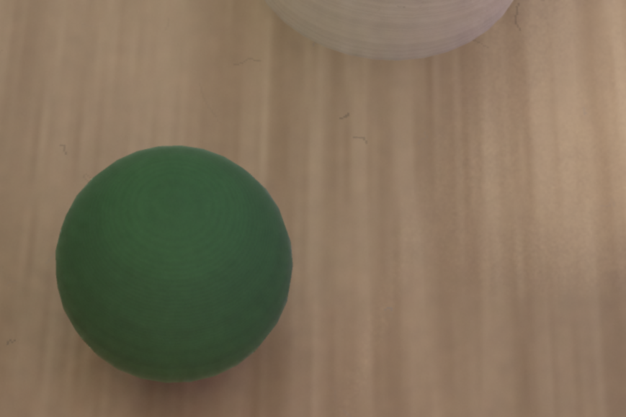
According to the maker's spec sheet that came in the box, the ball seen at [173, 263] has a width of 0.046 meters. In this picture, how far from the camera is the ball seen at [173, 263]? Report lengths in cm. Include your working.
Actual span = 4.6 cm (as stated)
Edge pixels: (57, 244), (289, 283)
Span in pixels = √((289 - 57)² + (283 - 244)²) = 235 px
Focal length ≈ 1700 px
Distance from the camera = focal length × actual span / span in pixels = 1700 × 4.6 / 235 = 33.3 cm
